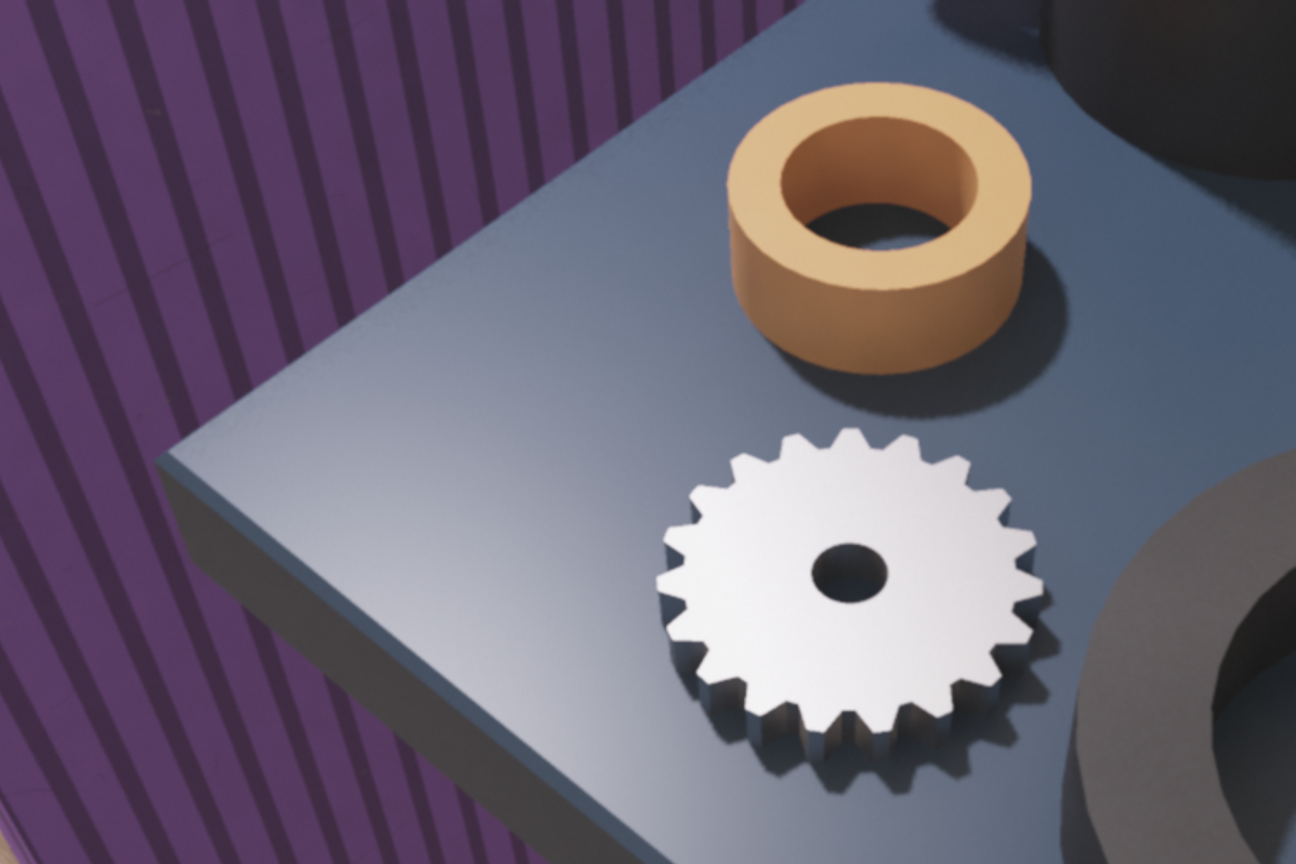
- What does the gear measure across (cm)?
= 5.4
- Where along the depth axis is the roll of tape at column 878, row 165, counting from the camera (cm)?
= 36.7
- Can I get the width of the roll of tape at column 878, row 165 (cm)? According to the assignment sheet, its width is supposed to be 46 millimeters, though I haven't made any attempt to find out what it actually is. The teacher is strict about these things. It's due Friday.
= 4.7
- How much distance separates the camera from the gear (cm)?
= 30.6
